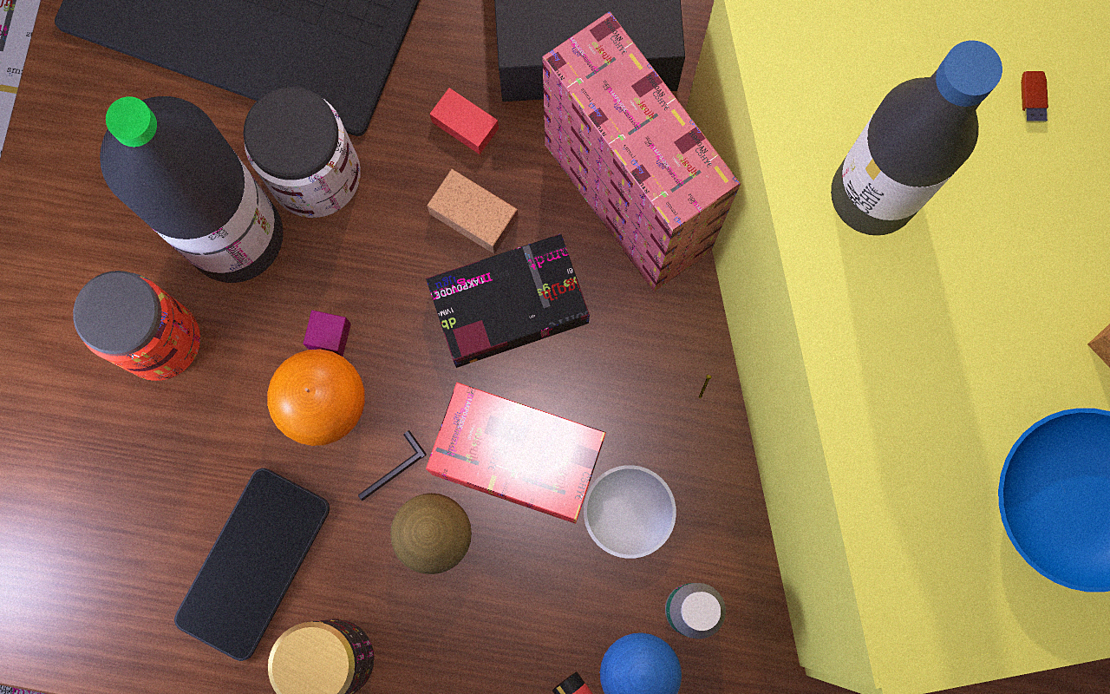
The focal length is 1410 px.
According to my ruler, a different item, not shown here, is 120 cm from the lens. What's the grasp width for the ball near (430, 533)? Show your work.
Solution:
Distance ≈ 115.1 cm
Endpoints: (402, 562), (459, 505)
Size in the image = √((459 - 402)² + (562 - 505)²) = 81 px
True size = distance · size in the image / focal length = 115.1 · 81 / 1410 = 6.6 cm
